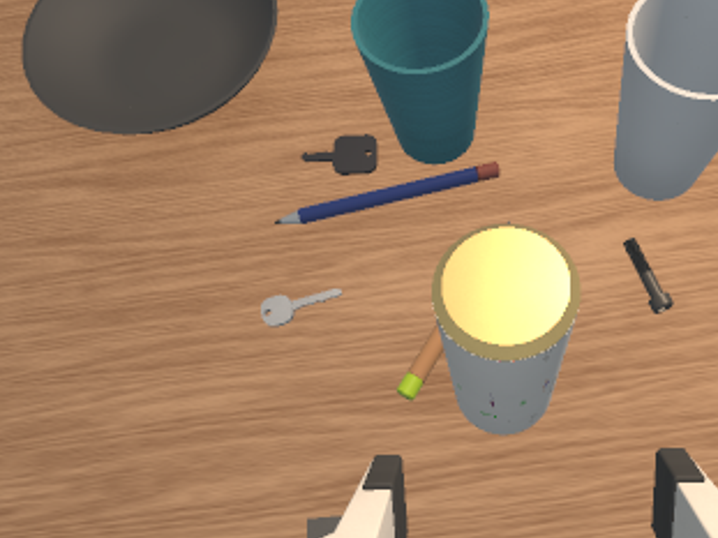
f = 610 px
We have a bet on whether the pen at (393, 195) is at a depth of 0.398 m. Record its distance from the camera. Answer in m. Approx. 0.387 m.
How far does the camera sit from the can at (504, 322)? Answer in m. Approx. 0.204 m.
